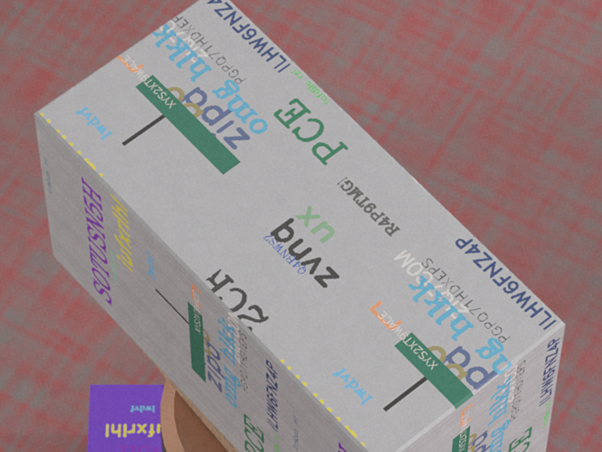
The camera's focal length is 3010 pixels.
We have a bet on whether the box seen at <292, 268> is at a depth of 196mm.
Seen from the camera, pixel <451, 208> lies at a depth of 1137mm.
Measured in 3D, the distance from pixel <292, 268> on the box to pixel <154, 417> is 306mm.
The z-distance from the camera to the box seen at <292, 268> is 756mm.
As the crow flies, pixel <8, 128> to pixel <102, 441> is 161mm.
